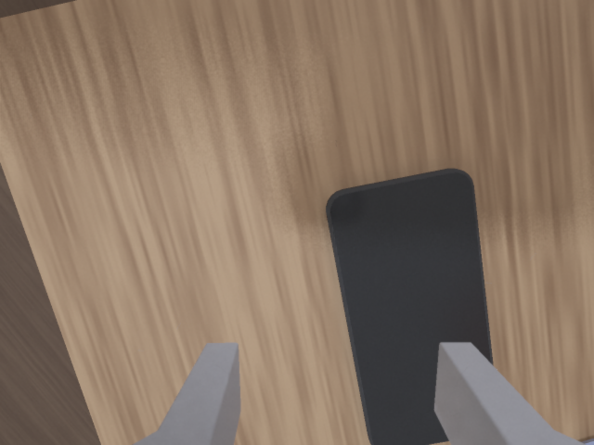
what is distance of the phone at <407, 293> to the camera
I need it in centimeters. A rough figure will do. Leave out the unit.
22
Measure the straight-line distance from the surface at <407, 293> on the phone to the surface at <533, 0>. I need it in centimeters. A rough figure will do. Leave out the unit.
16
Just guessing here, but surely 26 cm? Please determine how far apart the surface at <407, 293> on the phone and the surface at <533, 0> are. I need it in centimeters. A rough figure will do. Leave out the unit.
16
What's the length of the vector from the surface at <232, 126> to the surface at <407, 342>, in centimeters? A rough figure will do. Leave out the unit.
15
